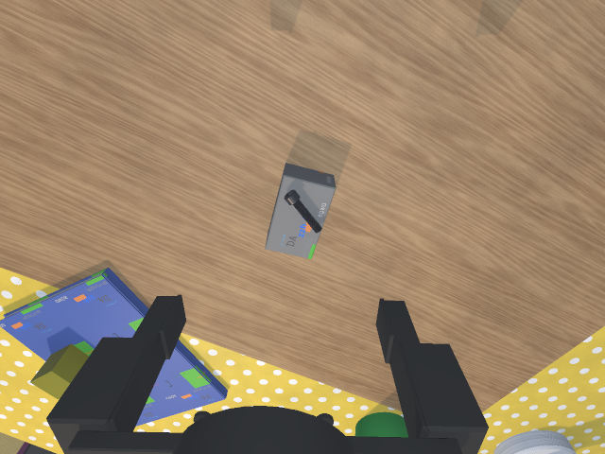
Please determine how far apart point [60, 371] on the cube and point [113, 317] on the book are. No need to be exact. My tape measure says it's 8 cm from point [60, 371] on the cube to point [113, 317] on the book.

8 cm.

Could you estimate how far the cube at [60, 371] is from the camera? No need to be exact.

37 cm.

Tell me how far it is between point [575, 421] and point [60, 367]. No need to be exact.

65 cm.

